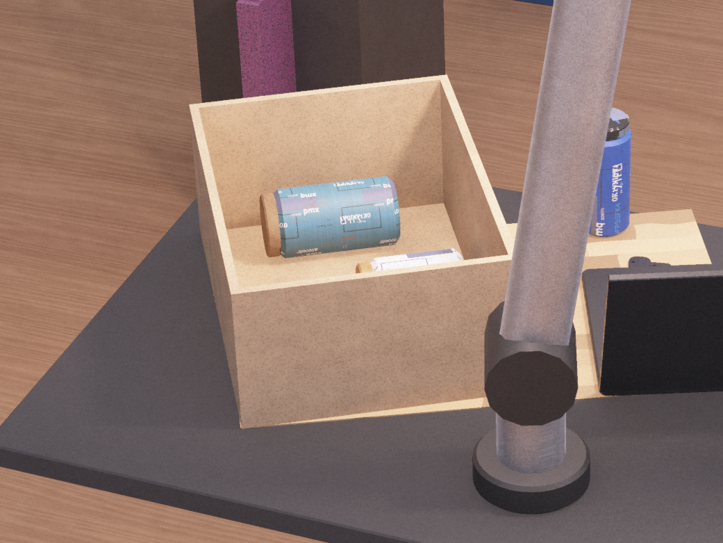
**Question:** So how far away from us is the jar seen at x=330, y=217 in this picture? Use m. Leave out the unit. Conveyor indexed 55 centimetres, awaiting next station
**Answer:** 3

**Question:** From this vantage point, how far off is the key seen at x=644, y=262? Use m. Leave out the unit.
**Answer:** 3

